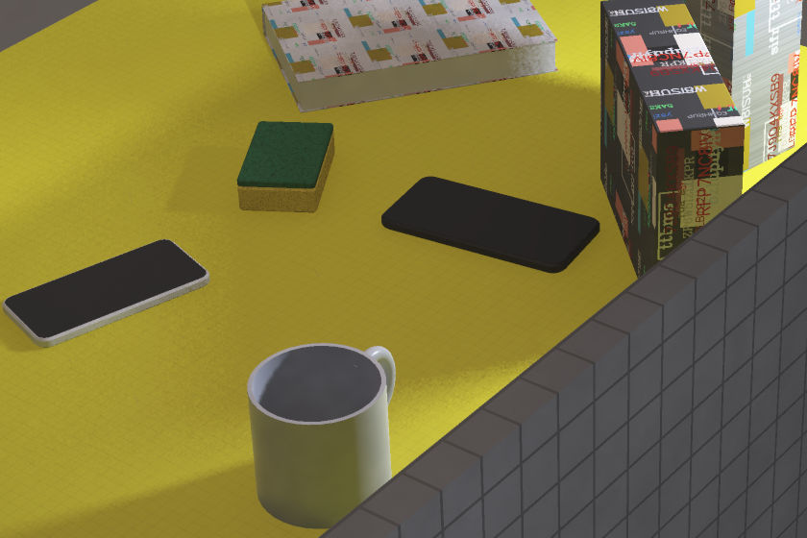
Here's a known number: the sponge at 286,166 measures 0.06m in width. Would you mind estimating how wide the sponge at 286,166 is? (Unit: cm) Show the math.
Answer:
Real size ≈ 6.0 cm (given)
So the width is 6.0 cm.
